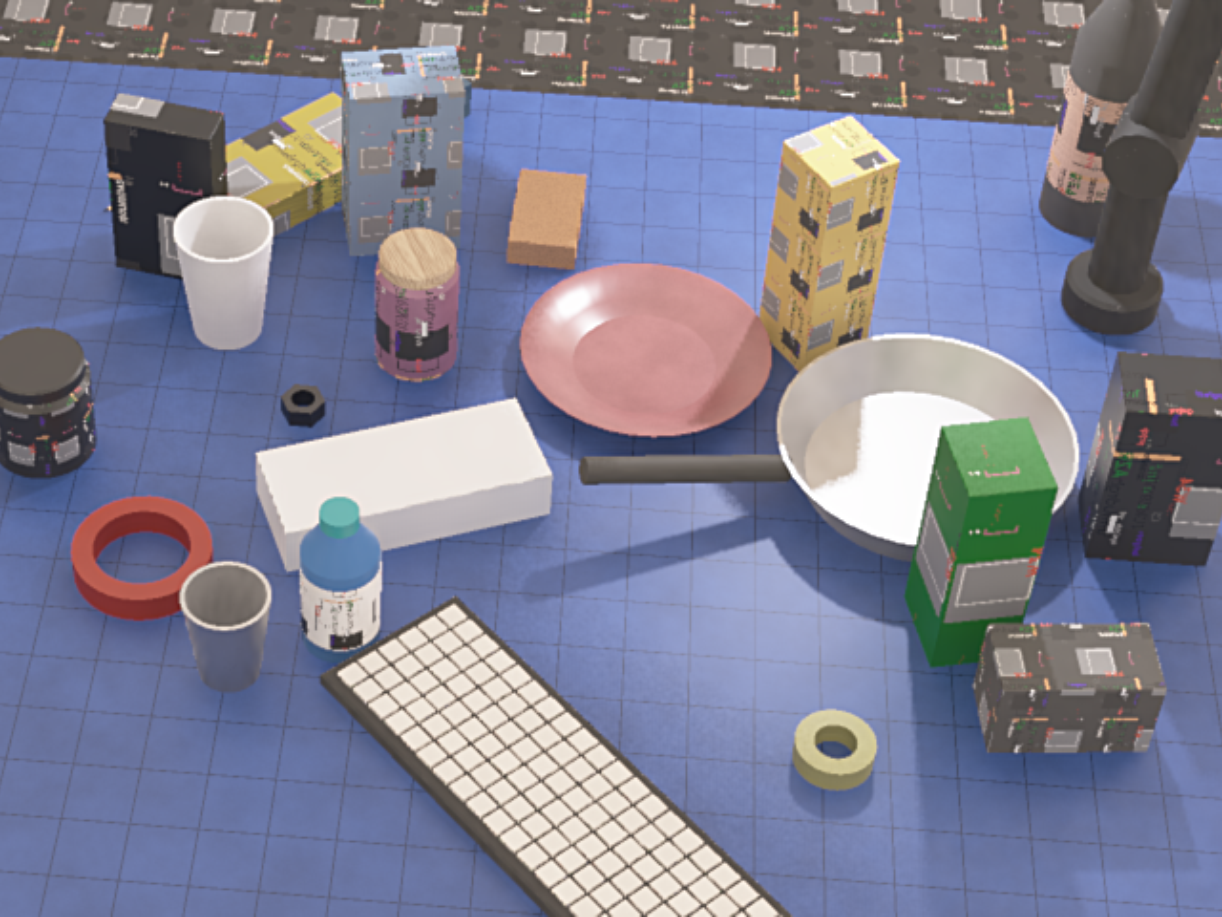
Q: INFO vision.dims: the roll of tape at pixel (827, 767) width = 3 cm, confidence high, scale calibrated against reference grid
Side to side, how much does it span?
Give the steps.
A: Real span = 3.0 cm (your figure)
So the width is 3.0 cm.
